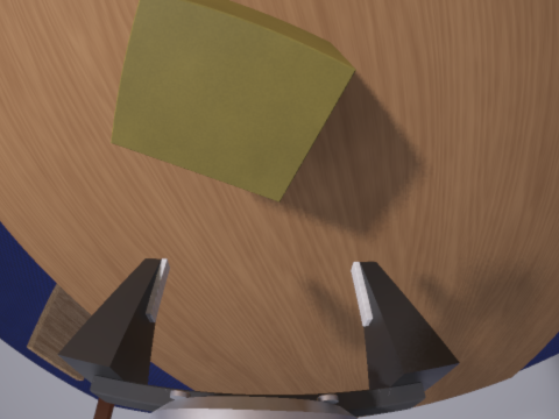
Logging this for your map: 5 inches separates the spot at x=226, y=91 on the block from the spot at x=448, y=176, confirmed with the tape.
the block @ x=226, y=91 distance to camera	3 inches
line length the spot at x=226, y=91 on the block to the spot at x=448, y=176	5 inches
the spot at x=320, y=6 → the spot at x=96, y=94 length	4 inches
